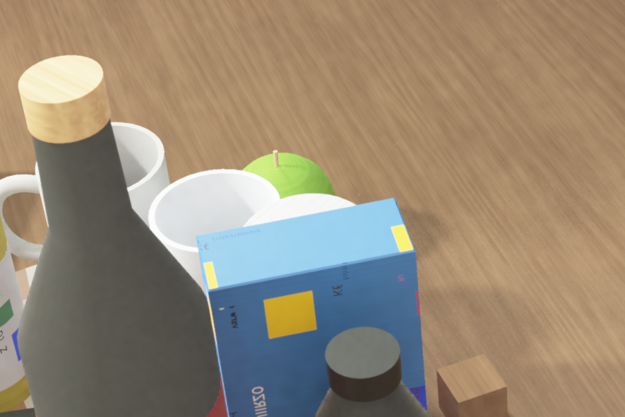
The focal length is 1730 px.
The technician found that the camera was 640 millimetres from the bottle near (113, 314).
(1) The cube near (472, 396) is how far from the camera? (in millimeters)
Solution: 853 millimetres
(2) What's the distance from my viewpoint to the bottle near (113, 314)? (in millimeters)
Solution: 640 millimetres
